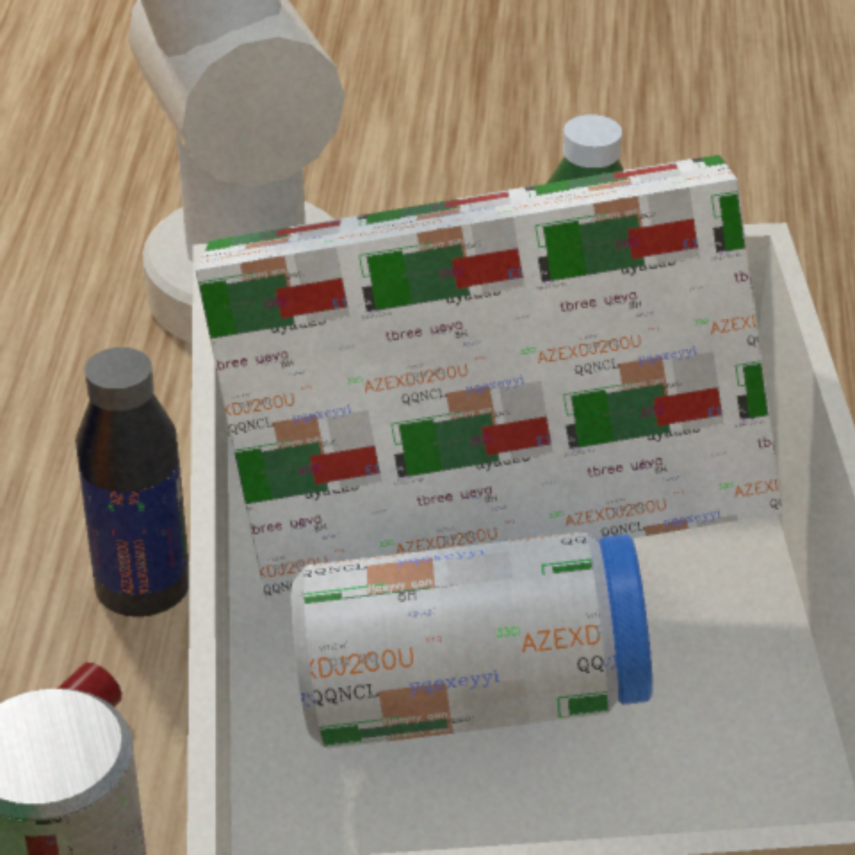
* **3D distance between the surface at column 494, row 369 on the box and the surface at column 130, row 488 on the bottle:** 0.178 metres
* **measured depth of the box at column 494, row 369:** 1.005 metres
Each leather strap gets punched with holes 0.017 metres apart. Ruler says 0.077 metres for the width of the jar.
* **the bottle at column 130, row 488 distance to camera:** 1.032 metres
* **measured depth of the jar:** 0.935 metres
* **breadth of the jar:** 0.077 metres
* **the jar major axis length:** 0.147 metres
